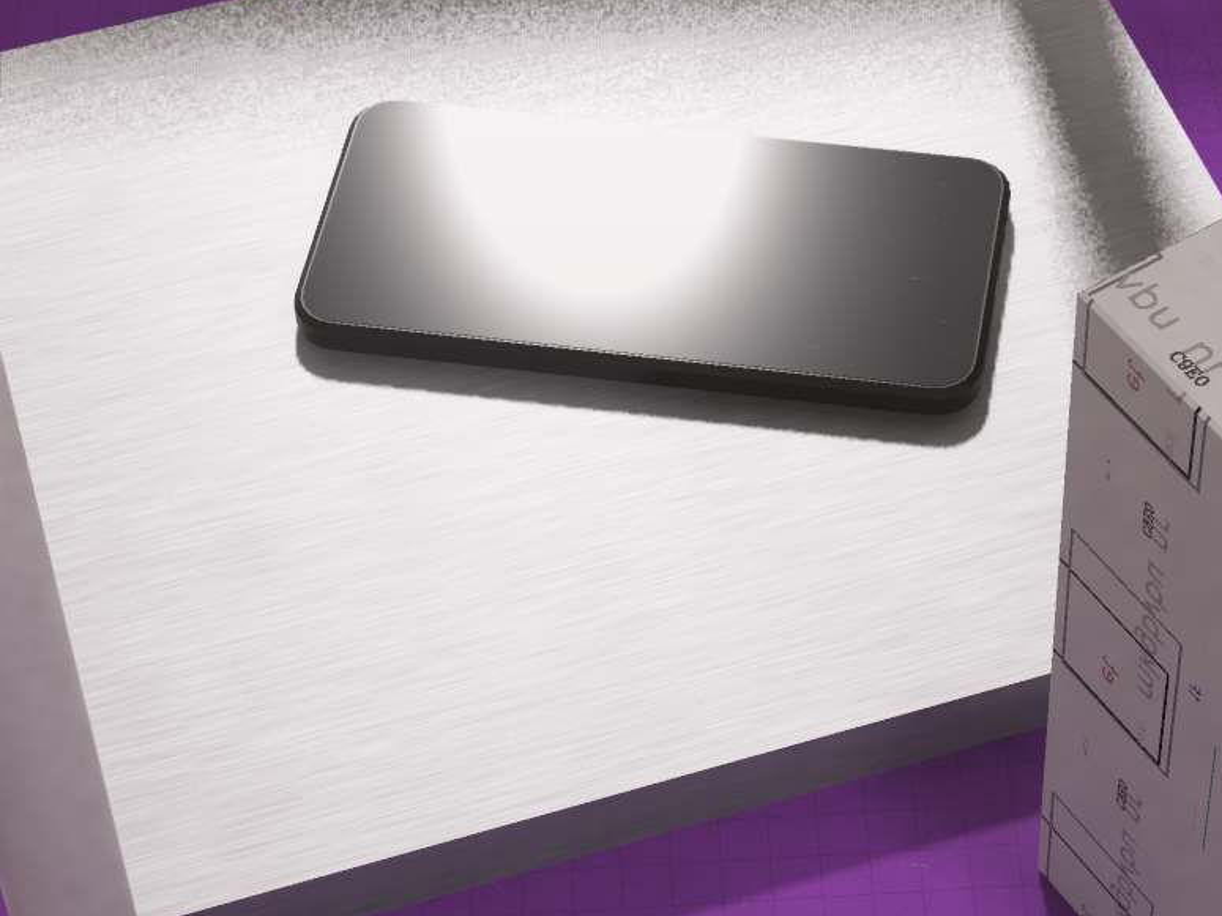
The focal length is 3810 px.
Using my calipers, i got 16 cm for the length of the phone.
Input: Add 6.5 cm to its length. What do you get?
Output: 22.5 cm
